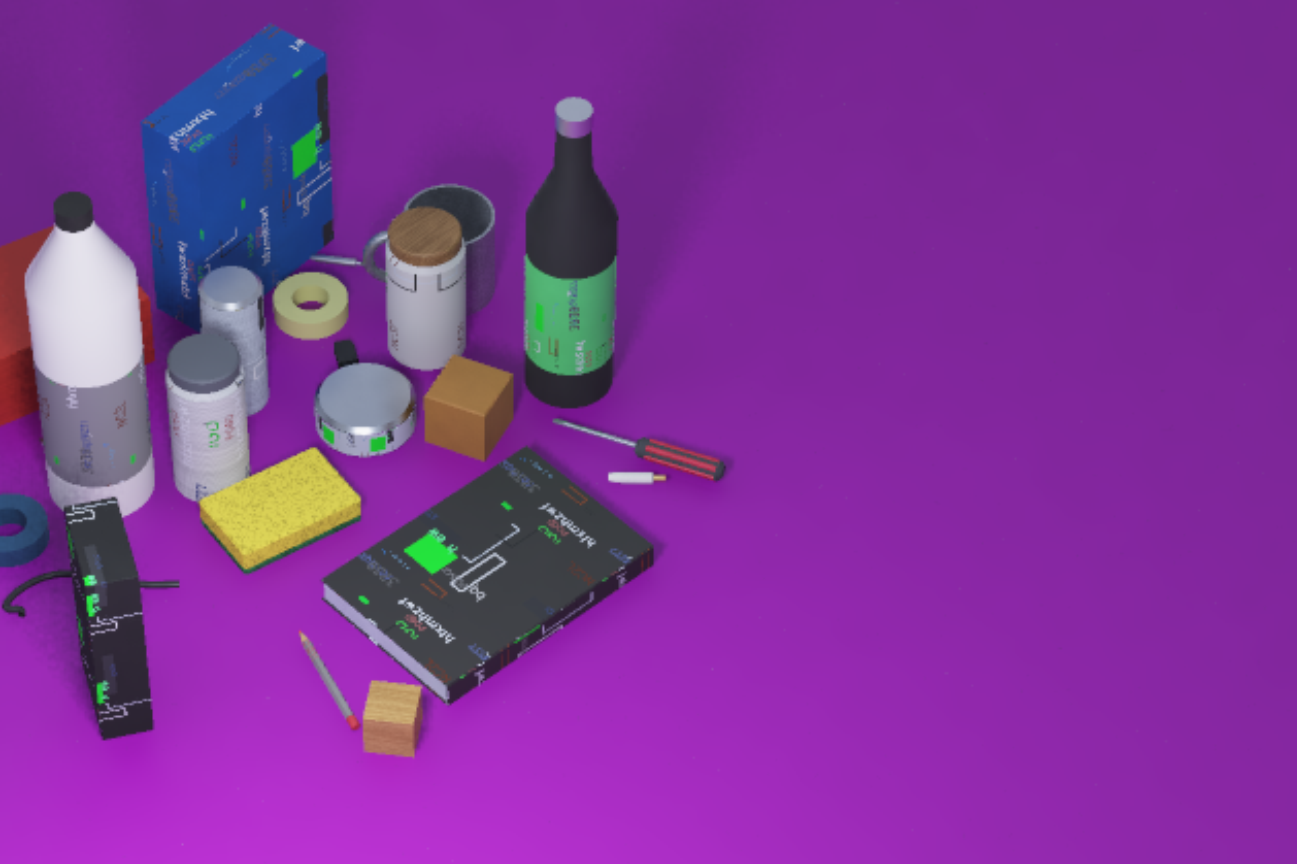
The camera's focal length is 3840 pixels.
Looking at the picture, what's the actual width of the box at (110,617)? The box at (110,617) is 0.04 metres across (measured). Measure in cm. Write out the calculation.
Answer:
True size = 4.0 cm (as stated)
Answer: 4.0 cm
